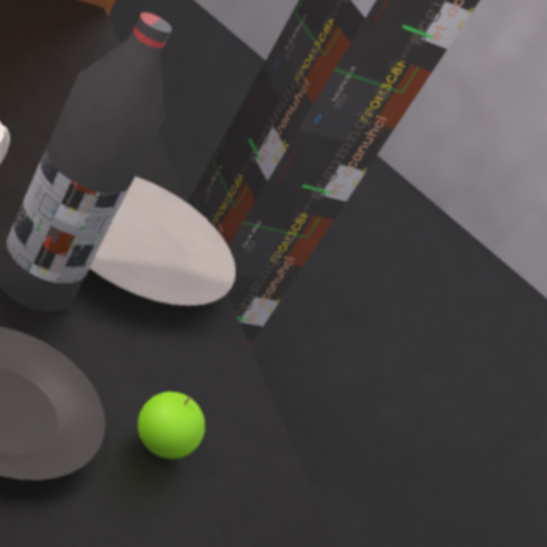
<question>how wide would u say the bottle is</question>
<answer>roughly 8.4cm</answer>
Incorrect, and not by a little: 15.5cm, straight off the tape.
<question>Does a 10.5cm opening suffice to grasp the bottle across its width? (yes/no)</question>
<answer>no</answer>
